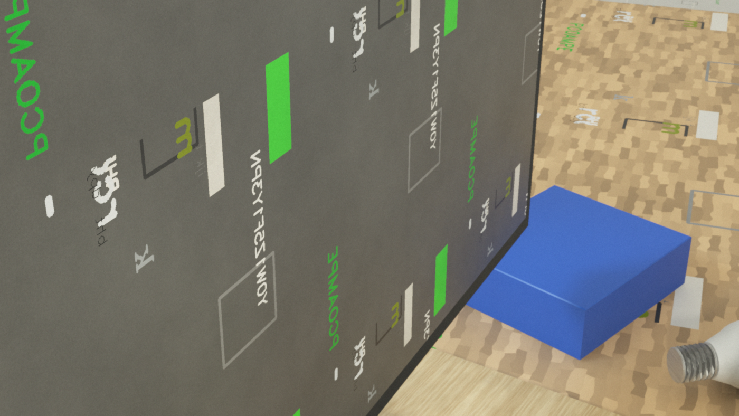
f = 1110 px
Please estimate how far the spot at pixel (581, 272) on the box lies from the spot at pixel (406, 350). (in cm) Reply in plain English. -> Roughly 25.6 centimeters.
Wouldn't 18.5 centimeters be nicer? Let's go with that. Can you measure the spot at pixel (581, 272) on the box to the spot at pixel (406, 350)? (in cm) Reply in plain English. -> I get 25.6 centimeters.
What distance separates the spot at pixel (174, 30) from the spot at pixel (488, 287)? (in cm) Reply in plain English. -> I get 52.7 centimeters.
